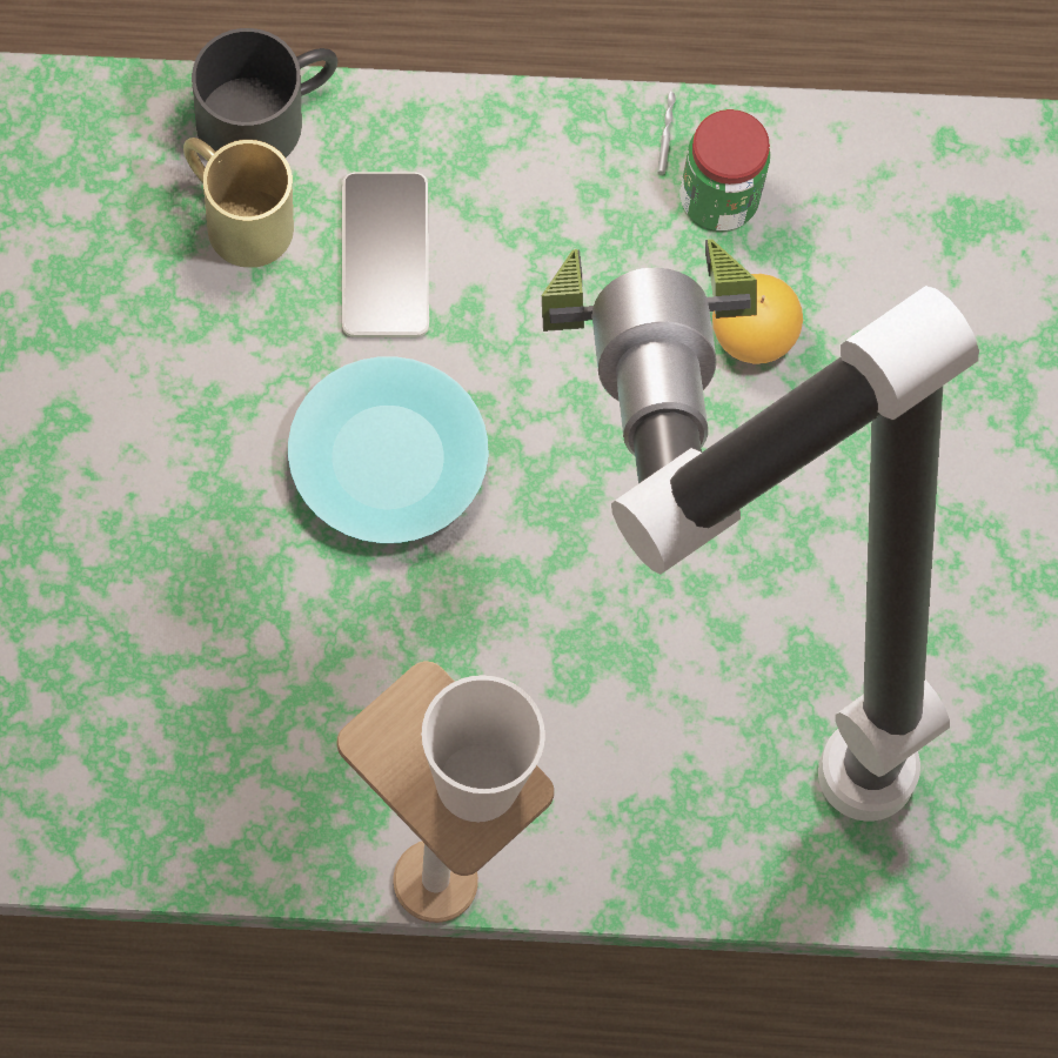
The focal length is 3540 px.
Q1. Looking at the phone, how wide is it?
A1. 0.07m.

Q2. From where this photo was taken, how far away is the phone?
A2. 2.83m.

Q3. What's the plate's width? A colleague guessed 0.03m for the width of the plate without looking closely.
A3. 0.15m.

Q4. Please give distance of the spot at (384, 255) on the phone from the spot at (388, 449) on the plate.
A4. 0.16m.

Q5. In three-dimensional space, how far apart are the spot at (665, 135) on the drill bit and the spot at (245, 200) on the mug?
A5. 0.34m.

